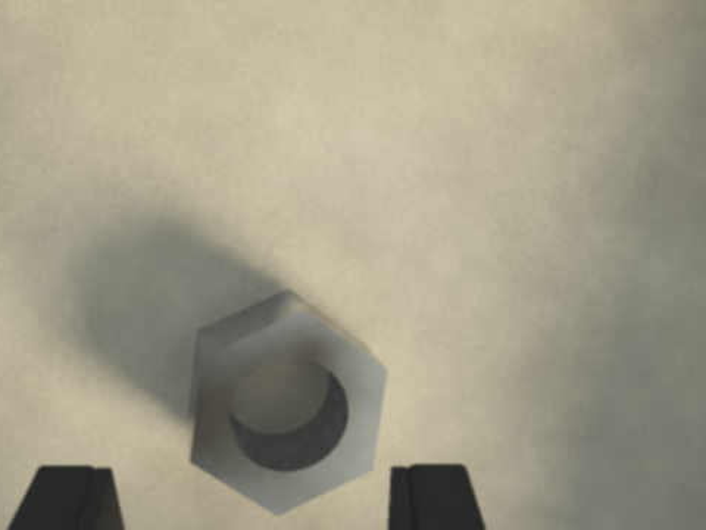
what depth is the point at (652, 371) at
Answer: The depth is 17.5 cm.
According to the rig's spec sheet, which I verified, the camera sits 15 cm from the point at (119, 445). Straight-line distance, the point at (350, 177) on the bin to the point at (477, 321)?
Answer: 3.8 cm
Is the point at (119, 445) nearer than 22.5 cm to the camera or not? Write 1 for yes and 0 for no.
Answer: 1
